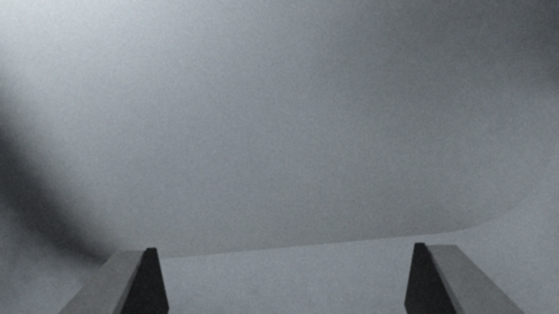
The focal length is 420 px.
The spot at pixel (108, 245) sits 219 mm from the camera.
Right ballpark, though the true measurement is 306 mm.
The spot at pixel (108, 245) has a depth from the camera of 306 mm.
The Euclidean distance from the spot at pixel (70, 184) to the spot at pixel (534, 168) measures 289 mm.
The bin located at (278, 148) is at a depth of 248 mm.
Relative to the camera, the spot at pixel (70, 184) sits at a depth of 265 mm.
